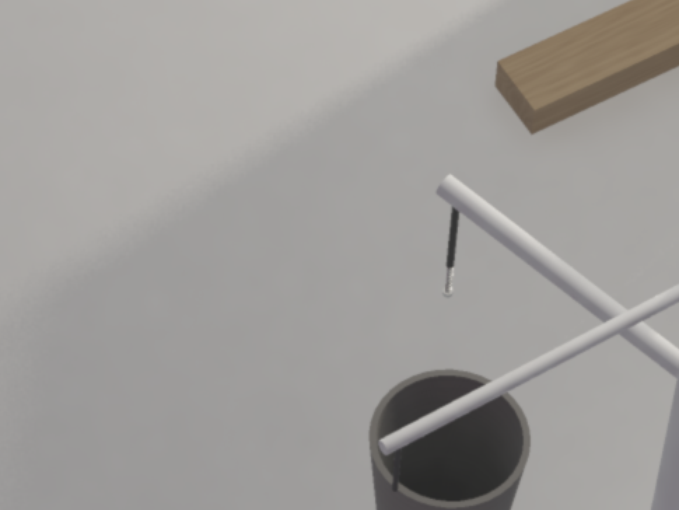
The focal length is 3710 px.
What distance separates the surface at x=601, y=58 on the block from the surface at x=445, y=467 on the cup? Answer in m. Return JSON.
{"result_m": 0.5}

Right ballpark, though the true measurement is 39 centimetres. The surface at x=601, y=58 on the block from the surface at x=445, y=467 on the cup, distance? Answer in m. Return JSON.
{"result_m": 0.39}

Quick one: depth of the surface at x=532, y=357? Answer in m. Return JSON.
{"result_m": 1.54}

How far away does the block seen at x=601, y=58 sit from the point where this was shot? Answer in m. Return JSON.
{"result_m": 1.61}

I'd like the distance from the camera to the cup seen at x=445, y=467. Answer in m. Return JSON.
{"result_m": 1.26}

